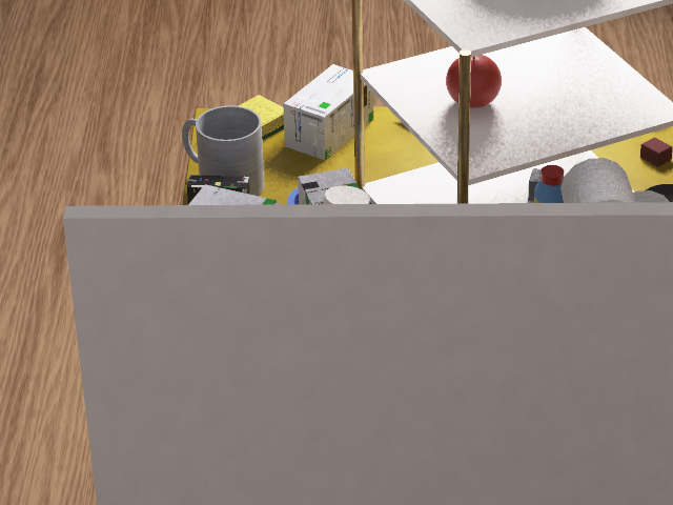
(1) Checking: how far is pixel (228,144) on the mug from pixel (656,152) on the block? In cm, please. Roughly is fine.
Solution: Straight line: 59 cm.
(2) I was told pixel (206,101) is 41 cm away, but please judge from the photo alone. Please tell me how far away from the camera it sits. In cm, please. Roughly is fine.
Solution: 438 cm, roughly.
